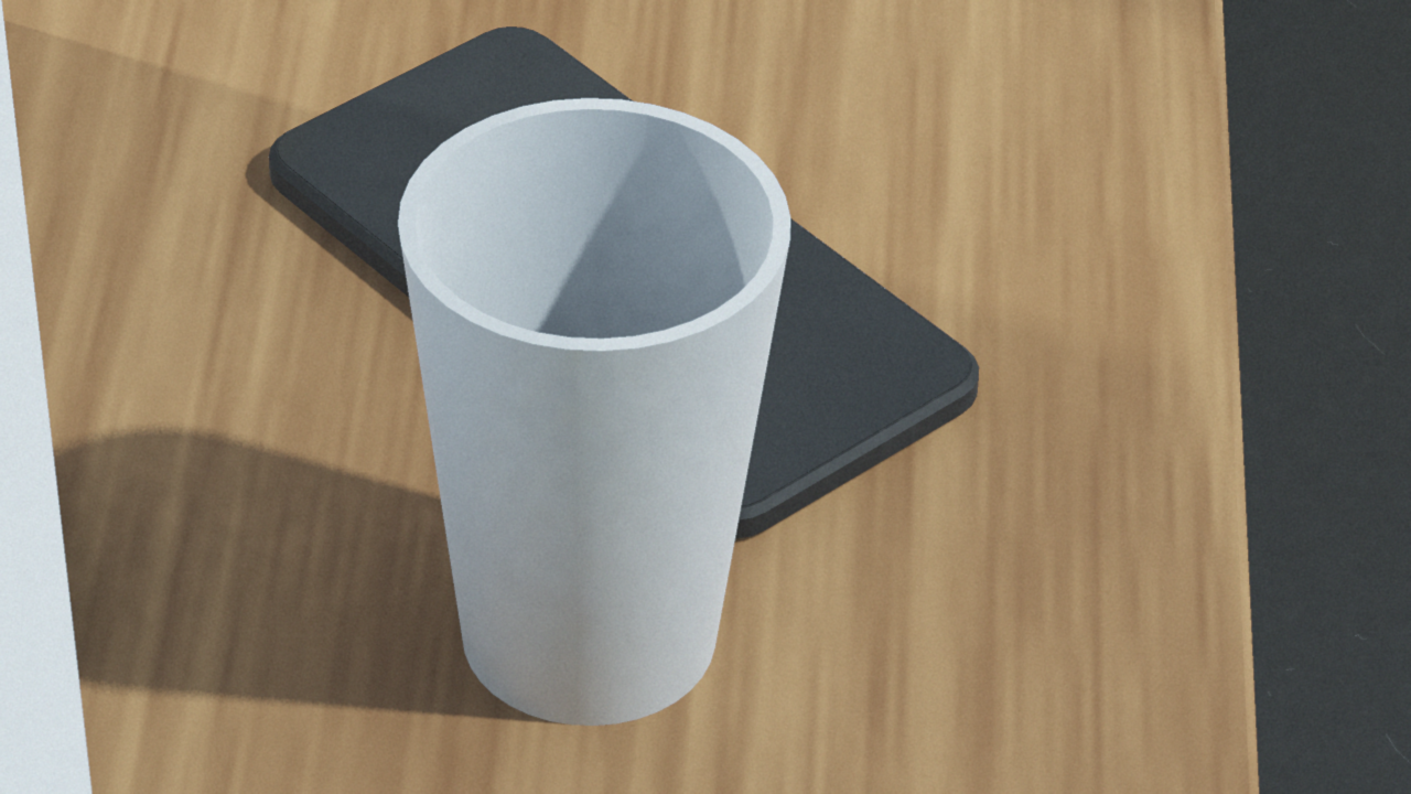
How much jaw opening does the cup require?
6 centimeters
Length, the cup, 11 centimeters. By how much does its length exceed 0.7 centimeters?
It works out to 10.3 centimeters.
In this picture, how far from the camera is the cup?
It's 76.5 centimeters away.
